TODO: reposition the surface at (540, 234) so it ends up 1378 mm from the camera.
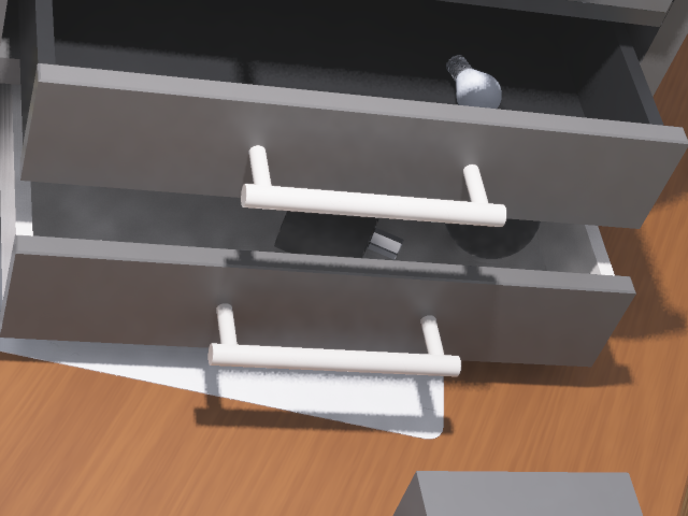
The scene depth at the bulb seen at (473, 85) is 875 mm.
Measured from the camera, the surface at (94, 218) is 885 mm away.
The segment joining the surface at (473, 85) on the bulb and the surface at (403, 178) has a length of 92 mm.
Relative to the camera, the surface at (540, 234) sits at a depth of 967 mm.
